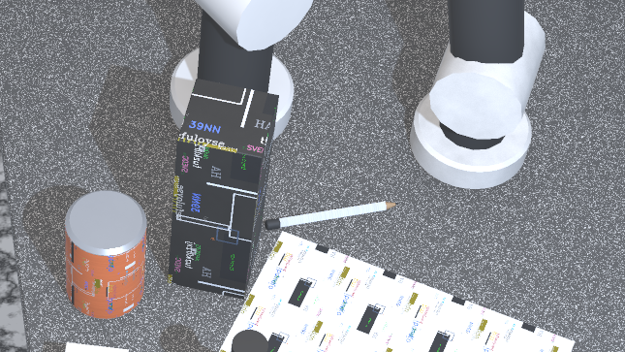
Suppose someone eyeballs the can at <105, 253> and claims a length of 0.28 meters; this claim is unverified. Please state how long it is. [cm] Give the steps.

Depth: about 164.3 cm
Opposite edges: (106, 190), (106, 318)
Apparent span = 318 - 190 = 128 px
Focal length: about 1780 px
True span = depth * apparent span / focal length = 164.3 * 128 / 1780 = 11.8 cm
